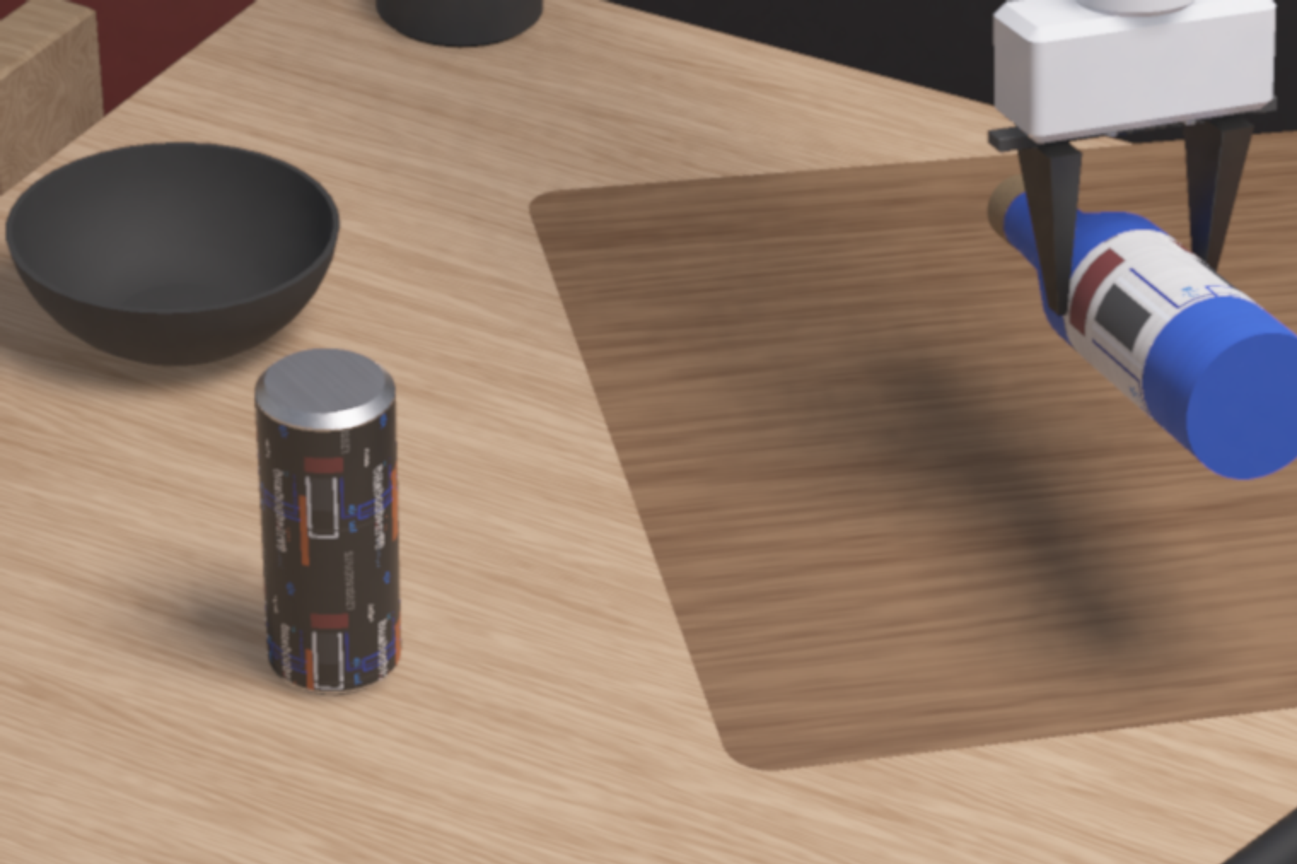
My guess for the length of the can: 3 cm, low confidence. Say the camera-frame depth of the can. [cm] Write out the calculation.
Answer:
Physical size ~ 14.0 cm
Edges: (322, 348), (338, 694)
Size in pixels = sqrt((338 - 322)**2 + (694 - 348)**2) = 346 px
Focal length ~ 3560 px
Depth = focal length * physical size / size in pixels = 3560 * 14.0 / 346 = 144.0 cm
